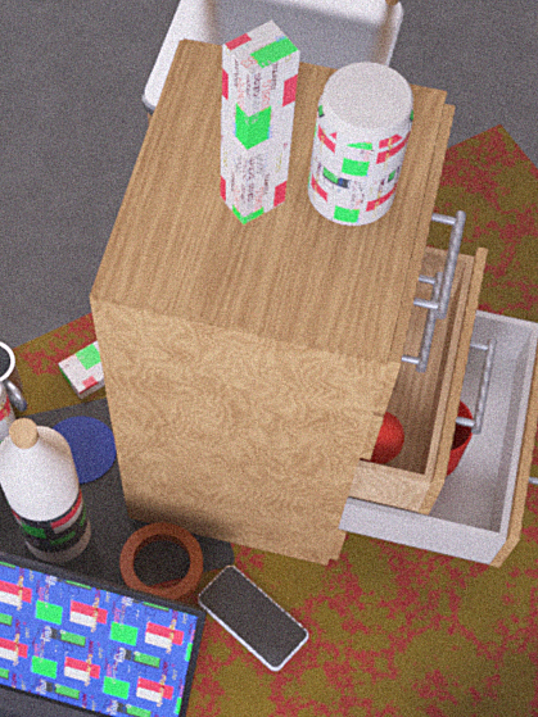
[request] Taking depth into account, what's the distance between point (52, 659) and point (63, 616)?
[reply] ~77 millimetres
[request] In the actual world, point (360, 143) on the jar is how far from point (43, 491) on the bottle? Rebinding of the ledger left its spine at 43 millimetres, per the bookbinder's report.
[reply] ~548 millimetres
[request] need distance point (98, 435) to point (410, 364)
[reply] ~454 millimetres
